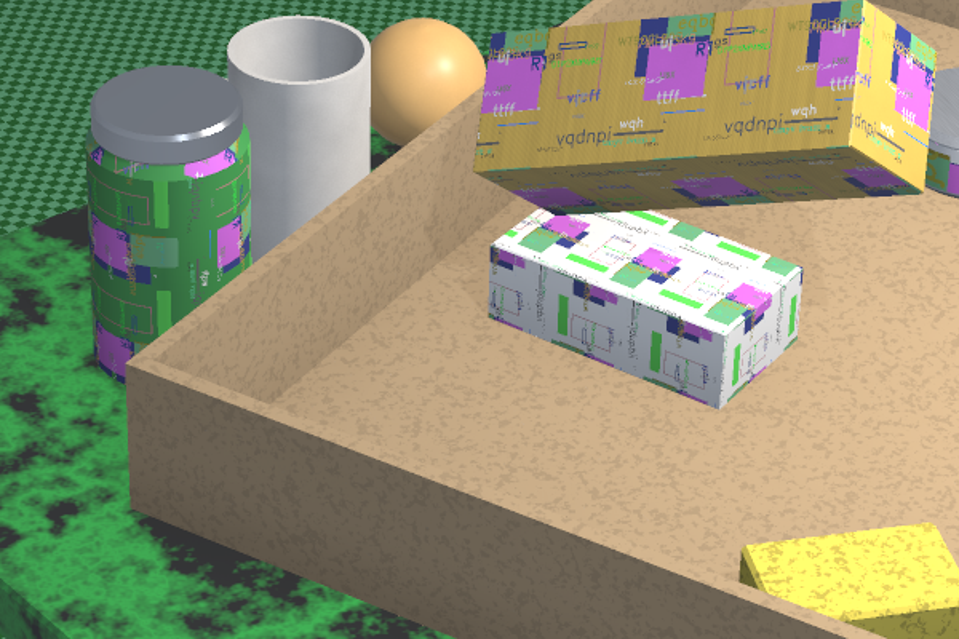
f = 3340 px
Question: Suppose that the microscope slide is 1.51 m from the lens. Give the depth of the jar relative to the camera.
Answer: about 1.45 m

